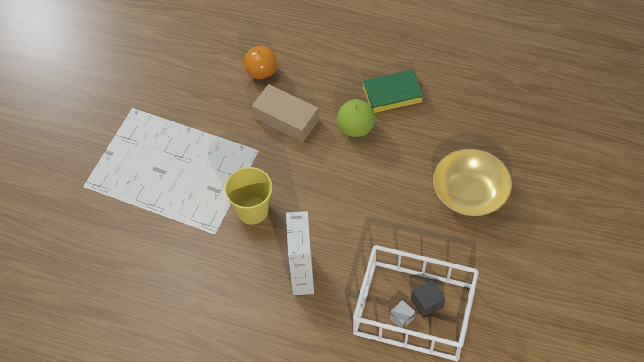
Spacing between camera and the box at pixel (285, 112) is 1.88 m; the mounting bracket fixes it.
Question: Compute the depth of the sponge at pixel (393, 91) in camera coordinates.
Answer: 1.93 m

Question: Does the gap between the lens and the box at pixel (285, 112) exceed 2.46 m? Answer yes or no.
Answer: no

